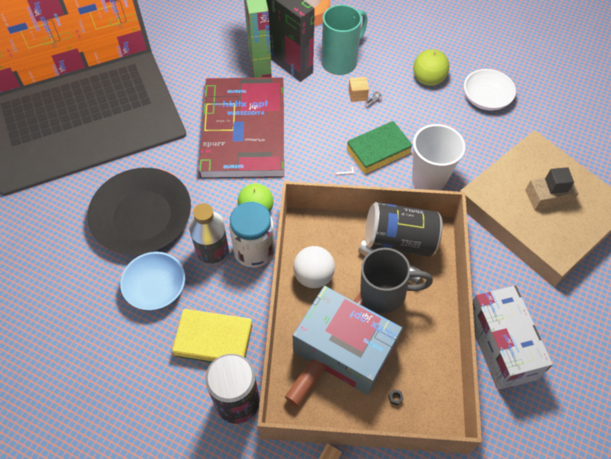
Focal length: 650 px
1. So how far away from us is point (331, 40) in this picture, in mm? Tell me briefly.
Depth: 1223 millimeters.
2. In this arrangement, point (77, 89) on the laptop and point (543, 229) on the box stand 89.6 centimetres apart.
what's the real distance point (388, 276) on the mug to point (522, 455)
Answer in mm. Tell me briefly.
I get 323 millimeters.
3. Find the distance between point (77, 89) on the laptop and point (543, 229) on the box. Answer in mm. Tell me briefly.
I get 896 millimeters.
